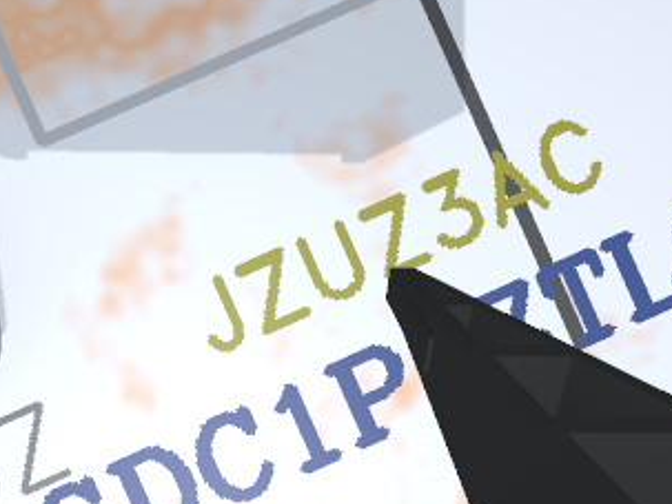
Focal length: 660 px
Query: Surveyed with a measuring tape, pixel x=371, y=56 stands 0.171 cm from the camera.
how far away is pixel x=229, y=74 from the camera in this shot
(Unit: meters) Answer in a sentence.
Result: It's roughly 0.164 m from the lens.
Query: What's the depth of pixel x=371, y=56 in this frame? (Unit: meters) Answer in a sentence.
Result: About 0.171 m, going by the photo. Is 0.171 cm a typo?
